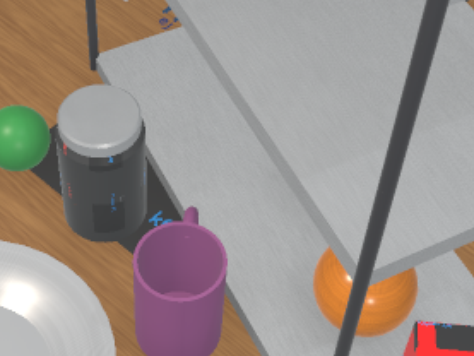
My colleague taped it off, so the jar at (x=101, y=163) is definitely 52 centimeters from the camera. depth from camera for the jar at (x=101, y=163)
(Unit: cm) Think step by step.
Distance from the camera = 52.0 cm, as given
Answer: 52.0 cm
